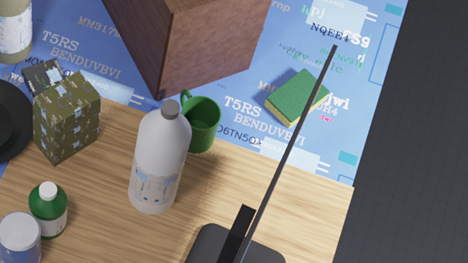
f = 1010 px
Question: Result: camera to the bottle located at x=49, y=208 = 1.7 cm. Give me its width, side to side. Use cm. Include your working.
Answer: 1.7 cm can't be right, so I'll go by the picture.
Depth ≈ 172.8 cm
Edges: (28, 210), (66, 210)
Span in pixels = 66 − 28 = 38 px
Physical span = depth × span in pixels / focal length = 172.8 × 38 / 1010 = 6.5 cm
